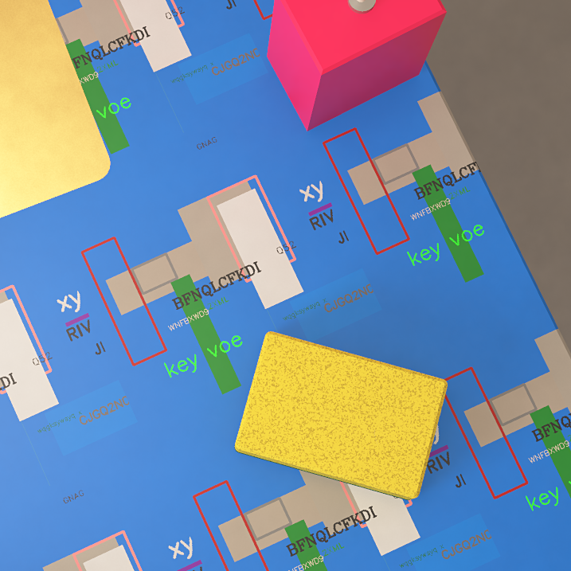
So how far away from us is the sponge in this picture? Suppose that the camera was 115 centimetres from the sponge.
115 centimetres.
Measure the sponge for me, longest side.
Roughly 11.1 centimetres.
